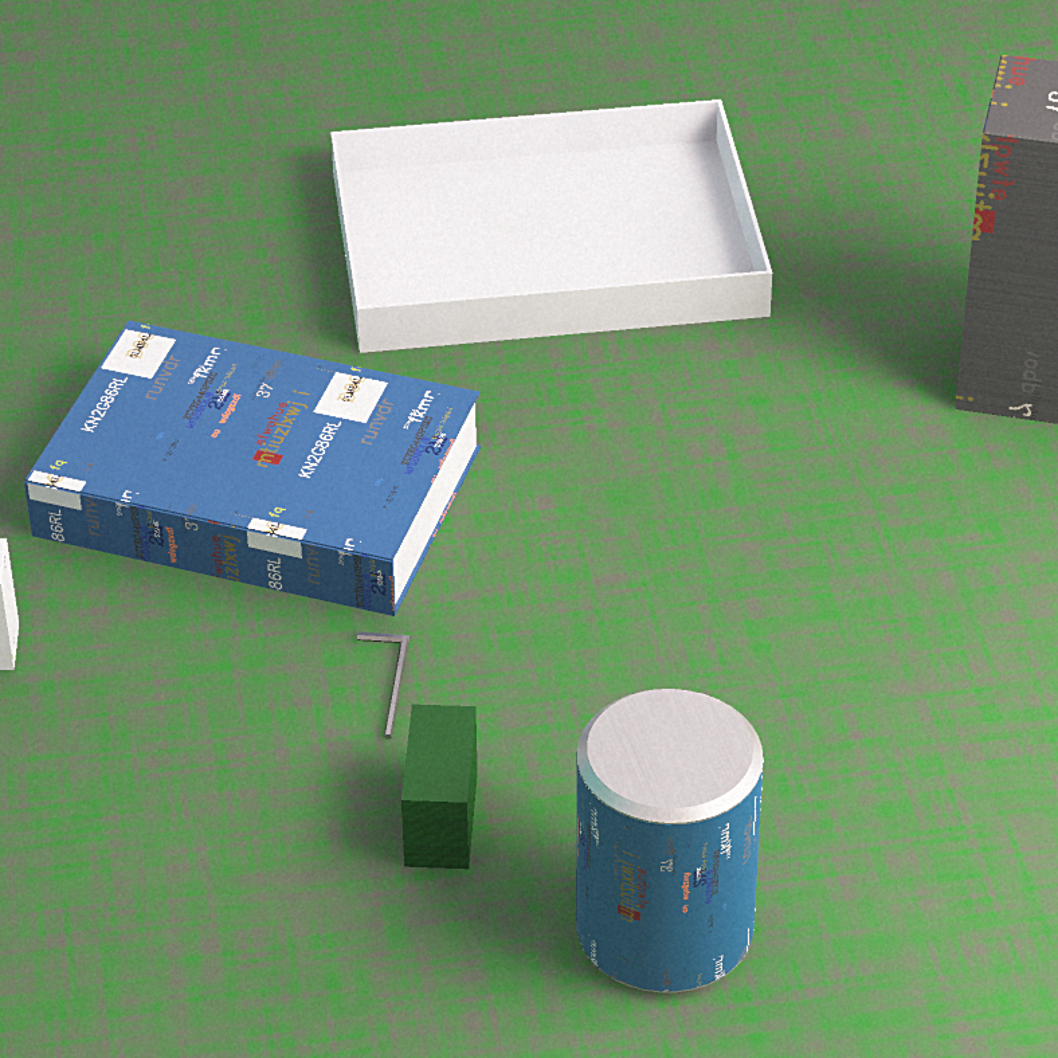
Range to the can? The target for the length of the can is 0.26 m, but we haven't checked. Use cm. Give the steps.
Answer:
Actual size ≈ 12.6 cm
Edges: (669, 689), (669, 991)
Size in the image = 991 − 689 = 302 px
Focal length ≈ 3430 px
Depth = focal length × actual size ÷ size in the image = 3430 × 12.6 ÷ 302 = 143.1 cm
